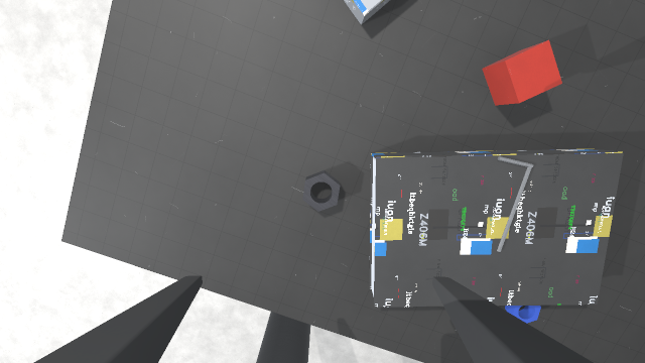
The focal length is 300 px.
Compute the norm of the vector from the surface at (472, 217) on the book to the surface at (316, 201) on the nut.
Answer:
I get 13.9 cm.
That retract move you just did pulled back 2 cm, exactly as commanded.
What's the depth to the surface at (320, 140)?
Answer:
Somewhere near 28.6 cm.
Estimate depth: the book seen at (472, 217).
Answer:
Its depth is about 26.6 cm.
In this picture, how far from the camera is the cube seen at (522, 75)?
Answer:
Roughly 23.9 cm from the viewpoint.
